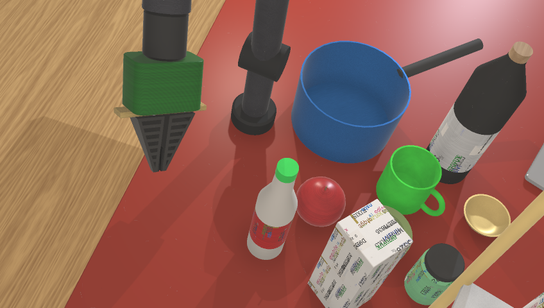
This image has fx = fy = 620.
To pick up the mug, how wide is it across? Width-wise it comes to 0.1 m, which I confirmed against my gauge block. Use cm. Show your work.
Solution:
True size ≈ 10.0 cm (from the question)
There's nothing to calculate: the width is 10.0 cm.
